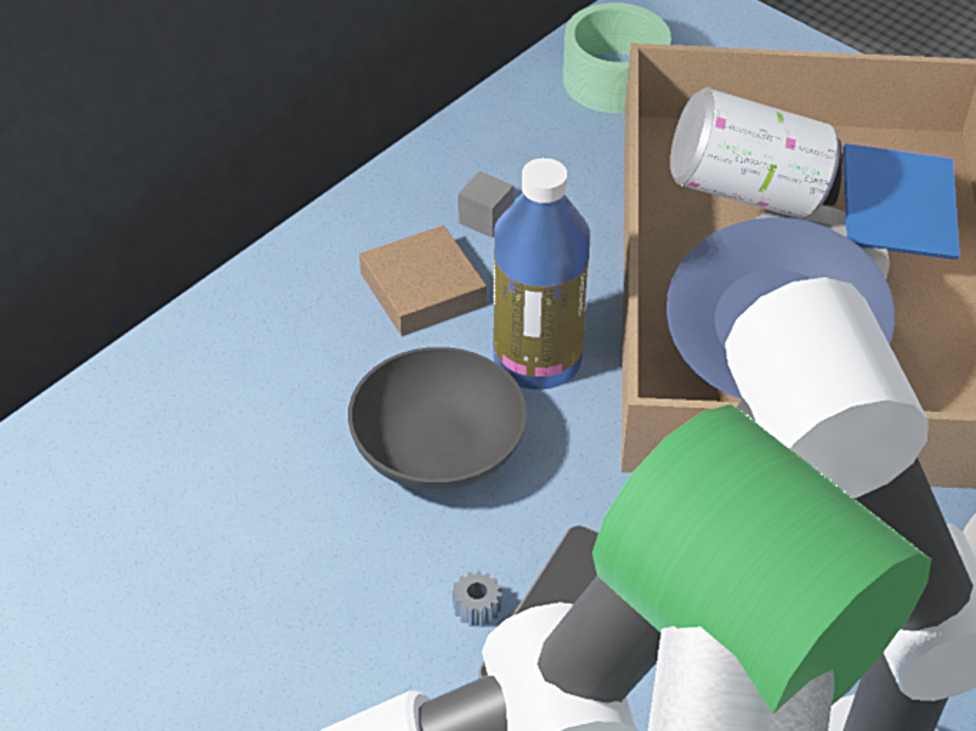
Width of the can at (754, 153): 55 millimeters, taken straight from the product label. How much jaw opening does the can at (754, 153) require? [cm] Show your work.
Real size = 5.5 cm, as given
There's nothing to calculate: the width is 5.5 cm.
